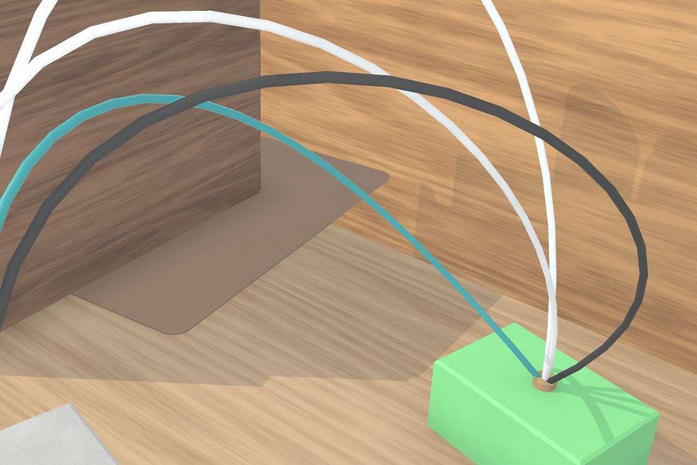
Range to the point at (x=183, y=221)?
80 cm.
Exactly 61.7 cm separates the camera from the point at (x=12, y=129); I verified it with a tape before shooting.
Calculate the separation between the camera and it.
It's 61.7 cm.
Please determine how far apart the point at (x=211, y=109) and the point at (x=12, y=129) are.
26.7 cm
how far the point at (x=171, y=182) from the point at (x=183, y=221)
Straight line: 4.5 cm.
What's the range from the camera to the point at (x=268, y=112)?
133.3 cm.
